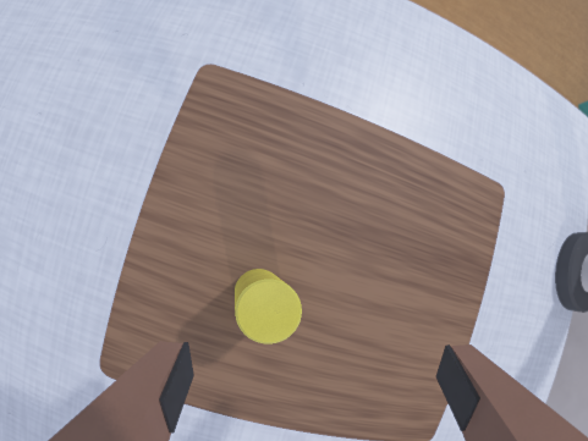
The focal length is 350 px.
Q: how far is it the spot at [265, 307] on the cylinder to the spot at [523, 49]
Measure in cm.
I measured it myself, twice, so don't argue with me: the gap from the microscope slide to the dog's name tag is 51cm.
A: 209
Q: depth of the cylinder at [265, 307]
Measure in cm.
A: 17.2
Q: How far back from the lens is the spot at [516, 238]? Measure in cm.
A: 28.7
